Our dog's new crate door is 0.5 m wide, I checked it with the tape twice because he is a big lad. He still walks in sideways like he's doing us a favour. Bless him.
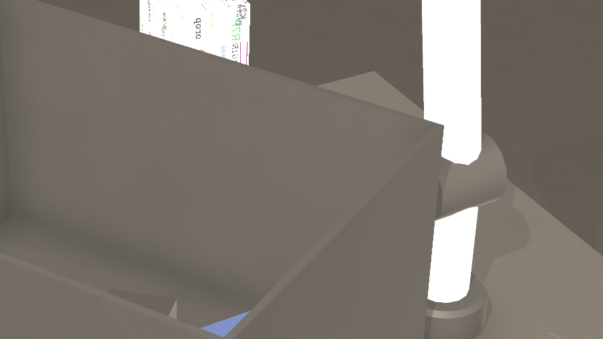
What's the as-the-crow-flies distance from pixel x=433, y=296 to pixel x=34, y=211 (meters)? ~0.36 m
